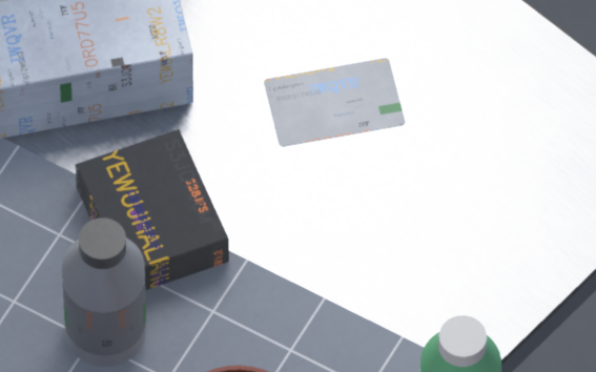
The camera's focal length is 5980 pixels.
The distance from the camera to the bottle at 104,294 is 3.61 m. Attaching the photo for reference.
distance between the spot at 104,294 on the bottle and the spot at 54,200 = 0.15 m
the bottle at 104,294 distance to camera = 3.61 m
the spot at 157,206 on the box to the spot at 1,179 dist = 0.11 m
